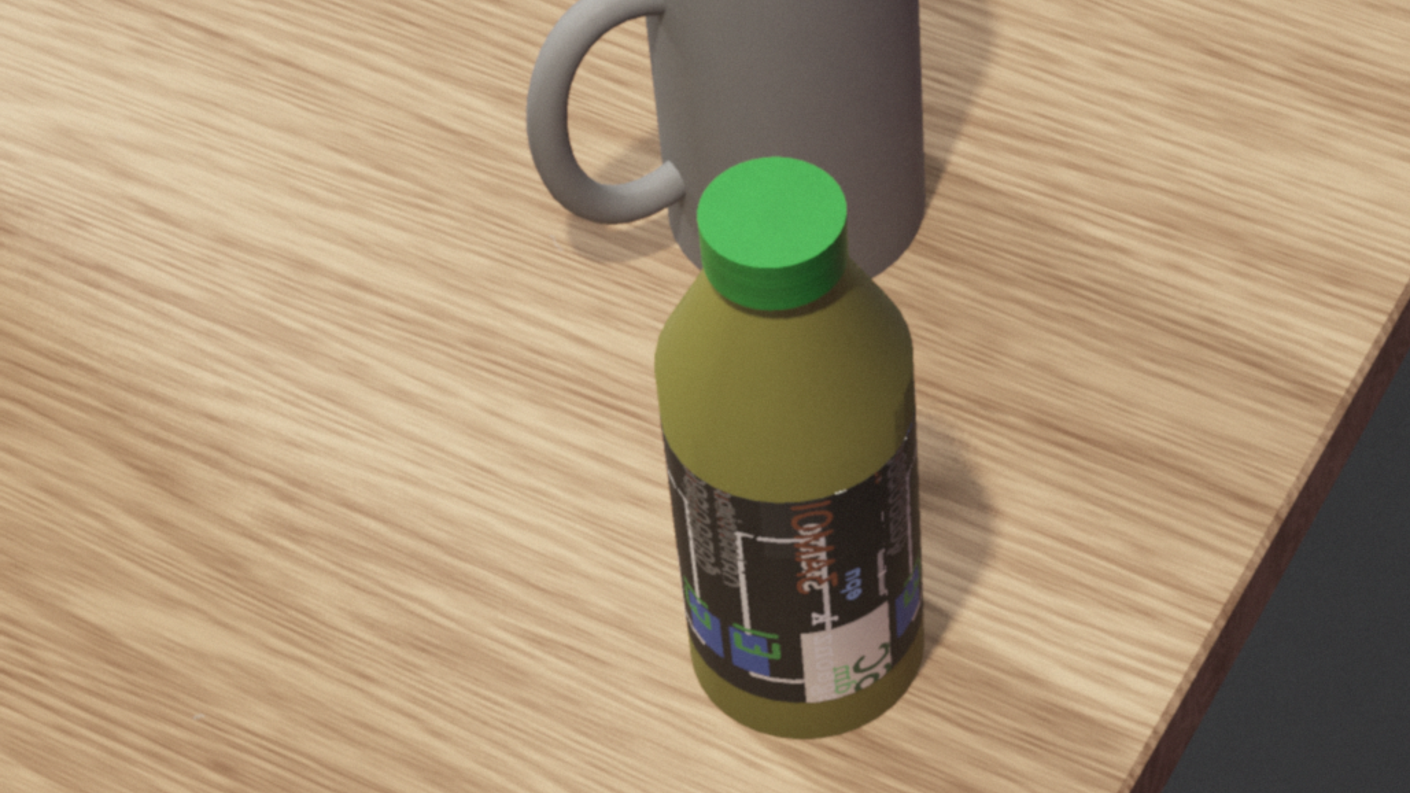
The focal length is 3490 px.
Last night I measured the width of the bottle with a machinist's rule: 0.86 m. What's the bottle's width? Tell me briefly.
Roughly 0.053 m. The 0.86 m figure must have the wrong number or unit.
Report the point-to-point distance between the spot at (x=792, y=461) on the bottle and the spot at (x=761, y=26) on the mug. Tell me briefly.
The distance is about 0.133 m.
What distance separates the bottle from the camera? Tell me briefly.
Estimated at 0.718 m.
